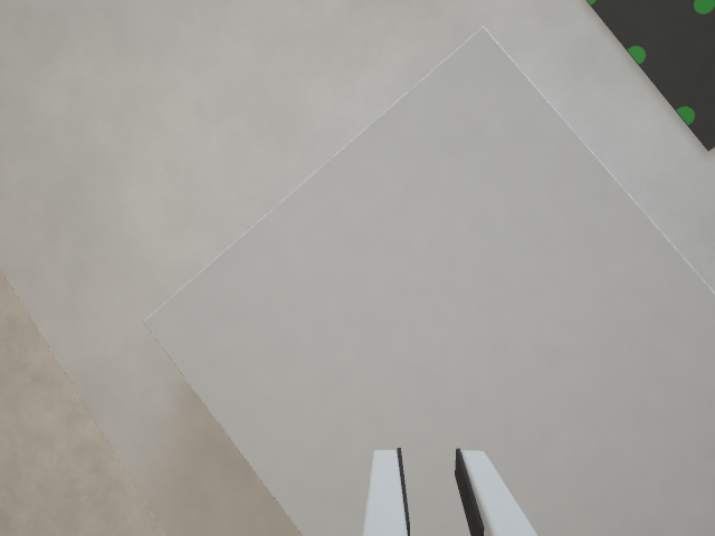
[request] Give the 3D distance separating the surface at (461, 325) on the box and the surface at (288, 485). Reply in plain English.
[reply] It's about 0.1m.
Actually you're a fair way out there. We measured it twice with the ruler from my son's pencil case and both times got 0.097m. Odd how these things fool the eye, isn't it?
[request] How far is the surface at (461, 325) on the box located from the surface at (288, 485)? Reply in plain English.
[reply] It comes to 0.097m.
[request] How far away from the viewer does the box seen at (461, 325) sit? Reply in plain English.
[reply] That's 0.203m.
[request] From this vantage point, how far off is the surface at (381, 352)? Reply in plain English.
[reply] That's 0.209m.
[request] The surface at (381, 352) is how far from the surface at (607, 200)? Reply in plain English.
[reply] It comes to 0.102m.
